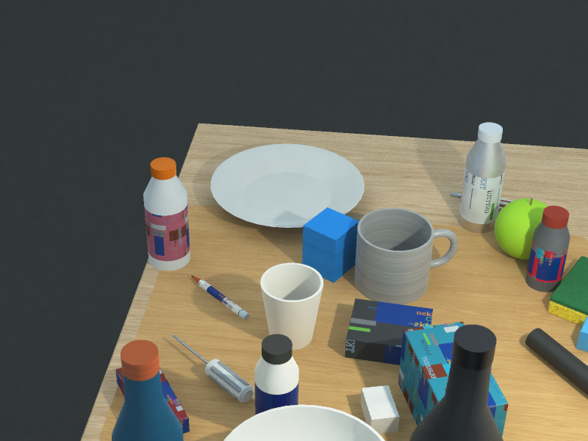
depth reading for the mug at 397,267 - 120 centimetres
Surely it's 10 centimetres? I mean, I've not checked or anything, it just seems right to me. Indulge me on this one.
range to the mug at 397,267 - 120 centimetres
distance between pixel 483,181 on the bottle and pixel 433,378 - 37 centimetres
